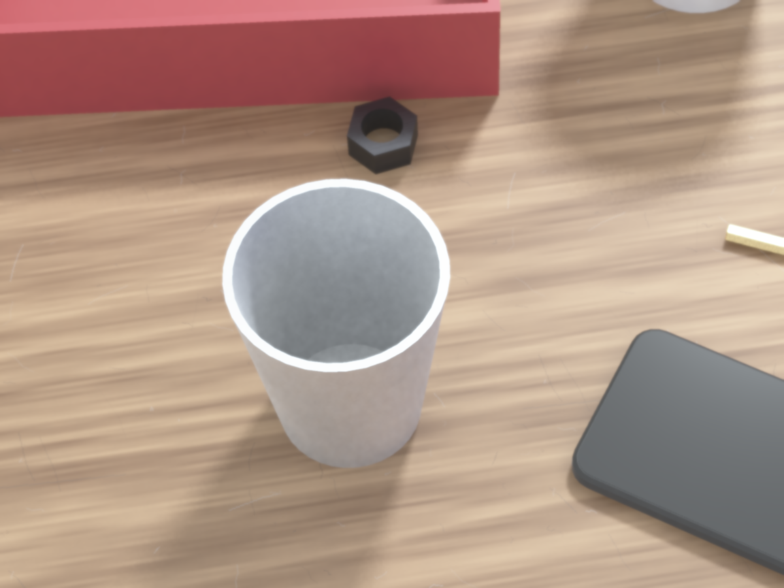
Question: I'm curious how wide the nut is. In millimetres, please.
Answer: Around 28 mm, I'd say.

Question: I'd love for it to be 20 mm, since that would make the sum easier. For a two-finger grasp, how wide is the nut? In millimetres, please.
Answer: It measures about 28 mm.

